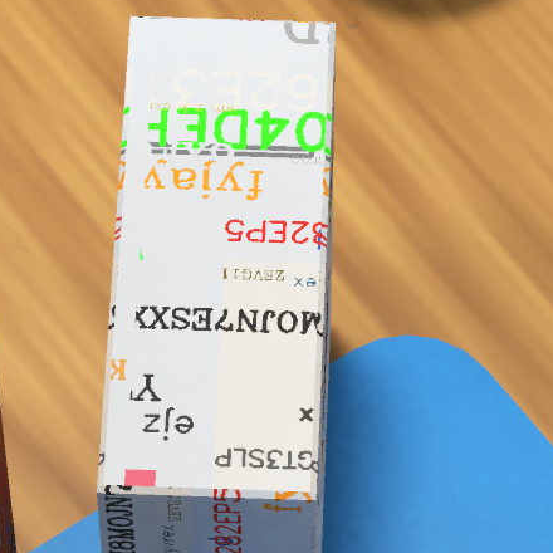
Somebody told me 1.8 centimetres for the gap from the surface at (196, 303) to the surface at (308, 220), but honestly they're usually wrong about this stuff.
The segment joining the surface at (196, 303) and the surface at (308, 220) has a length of 2 centimetres.
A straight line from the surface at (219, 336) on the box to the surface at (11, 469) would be 9.3 centimetres long.
